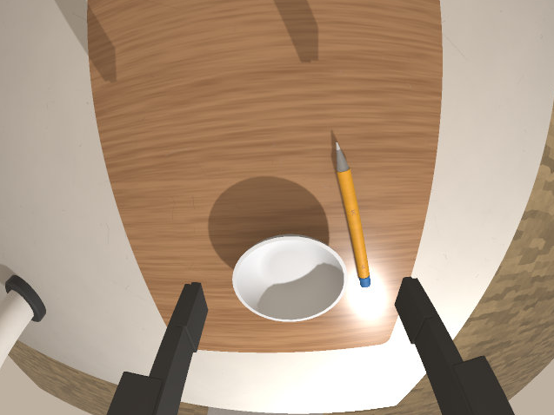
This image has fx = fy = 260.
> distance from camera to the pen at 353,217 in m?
0.195
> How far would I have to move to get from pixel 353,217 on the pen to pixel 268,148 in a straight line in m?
0.082
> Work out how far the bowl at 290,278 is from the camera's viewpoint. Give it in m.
0.23
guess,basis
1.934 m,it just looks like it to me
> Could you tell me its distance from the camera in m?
0.23
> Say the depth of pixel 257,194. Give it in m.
0.2
